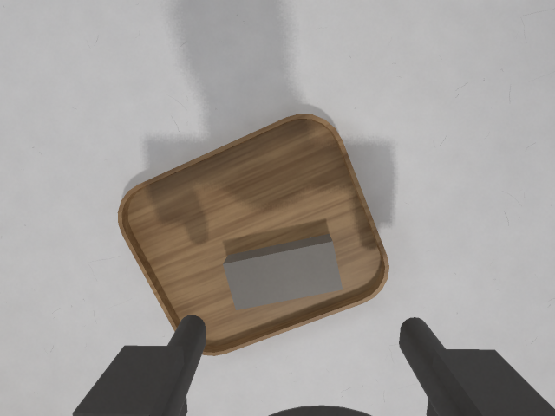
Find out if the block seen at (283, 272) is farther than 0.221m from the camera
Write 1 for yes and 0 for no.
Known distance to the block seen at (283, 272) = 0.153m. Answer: 0
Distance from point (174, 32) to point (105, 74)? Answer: 0.04m.
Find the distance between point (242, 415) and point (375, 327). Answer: 0.098m.
